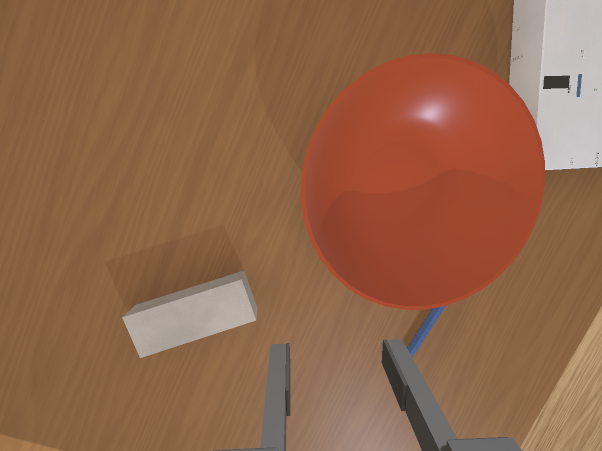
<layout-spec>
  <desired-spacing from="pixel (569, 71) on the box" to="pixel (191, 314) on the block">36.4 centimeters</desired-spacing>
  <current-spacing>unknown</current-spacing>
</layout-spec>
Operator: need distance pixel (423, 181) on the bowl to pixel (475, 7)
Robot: Looks like 14.4 centimeters.
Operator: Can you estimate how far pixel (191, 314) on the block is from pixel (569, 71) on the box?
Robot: ~34.3 centimeters
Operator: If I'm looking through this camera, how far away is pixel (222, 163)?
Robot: About 24.4 centimeters from the camera.
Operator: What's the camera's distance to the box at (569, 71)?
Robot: That's 22.8 centimeters.
